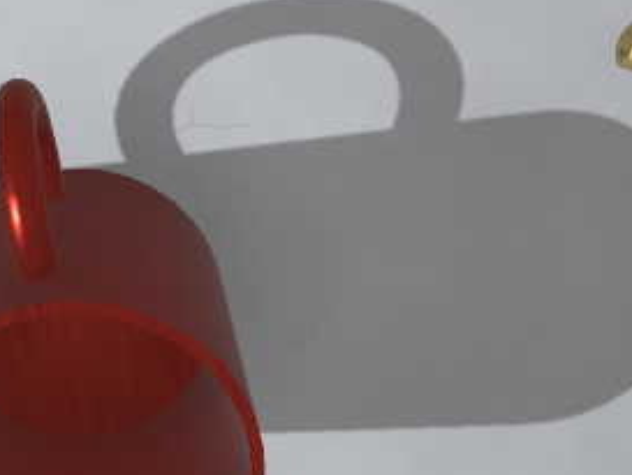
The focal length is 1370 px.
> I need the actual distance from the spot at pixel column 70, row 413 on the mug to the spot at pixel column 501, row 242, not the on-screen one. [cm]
13.2 centimeters.
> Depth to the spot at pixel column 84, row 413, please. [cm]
39 centimeters.
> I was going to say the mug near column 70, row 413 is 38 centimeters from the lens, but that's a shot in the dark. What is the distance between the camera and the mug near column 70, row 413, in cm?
38.9 centimeters.
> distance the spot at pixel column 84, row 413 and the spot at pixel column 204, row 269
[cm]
7.3 centimeters.
